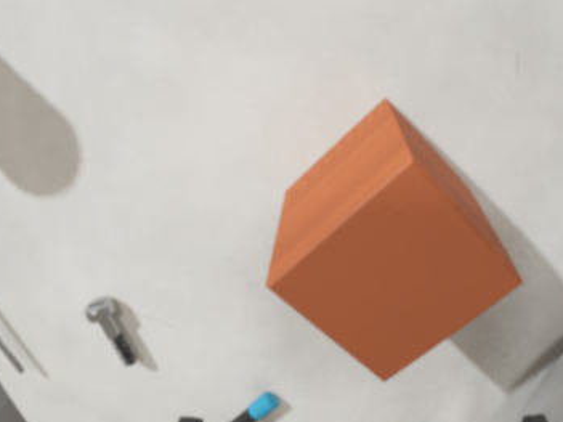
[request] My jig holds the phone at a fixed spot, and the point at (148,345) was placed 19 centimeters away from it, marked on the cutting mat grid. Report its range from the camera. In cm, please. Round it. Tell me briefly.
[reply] It's 19 centimeters.
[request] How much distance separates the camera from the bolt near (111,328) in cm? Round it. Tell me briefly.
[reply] That's 18 centimeters.
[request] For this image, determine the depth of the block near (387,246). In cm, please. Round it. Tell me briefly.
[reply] The depth is 10 centimeters.
